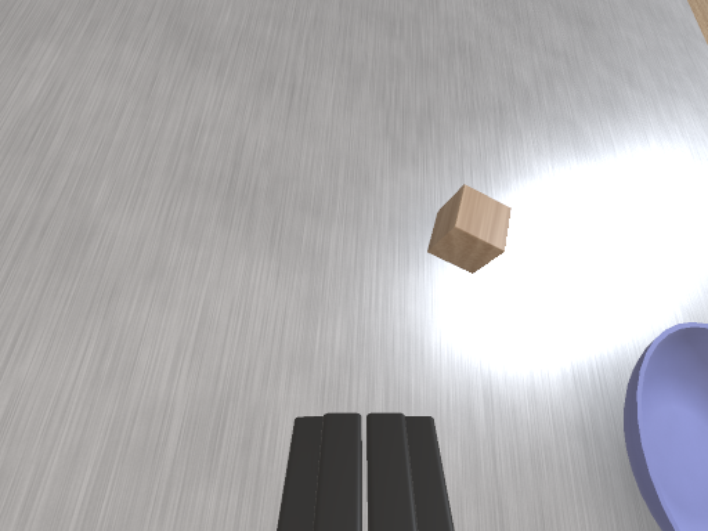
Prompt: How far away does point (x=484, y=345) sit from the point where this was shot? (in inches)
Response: 9.8

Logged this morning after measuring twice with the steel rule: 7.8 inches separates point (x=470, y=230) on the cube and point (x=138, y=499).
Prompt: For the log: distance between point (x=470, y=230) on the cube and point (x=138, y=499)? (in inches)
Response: 7.8

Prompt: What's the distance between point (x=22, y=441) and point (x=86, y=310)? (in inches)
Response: 2.1

